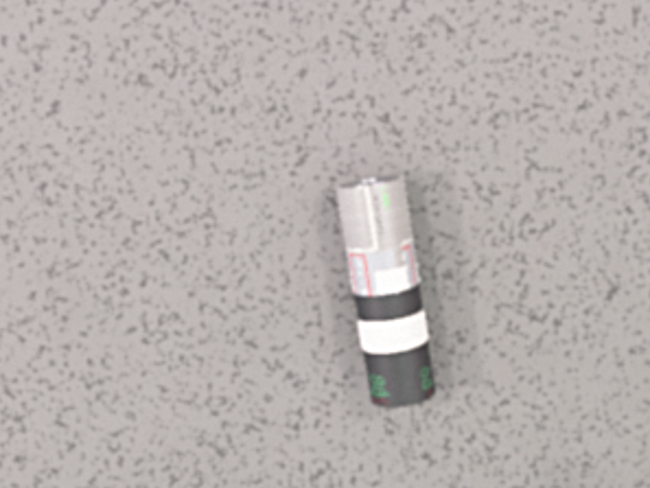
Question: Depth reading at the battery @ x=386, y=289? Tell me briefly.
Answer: 0.305 metres, roughly.

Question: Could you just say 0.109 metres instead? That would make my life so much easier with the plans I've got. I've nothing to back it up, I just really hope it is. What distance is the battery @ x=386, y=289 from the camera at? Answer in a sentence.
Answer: The depth is 0.305 metres.

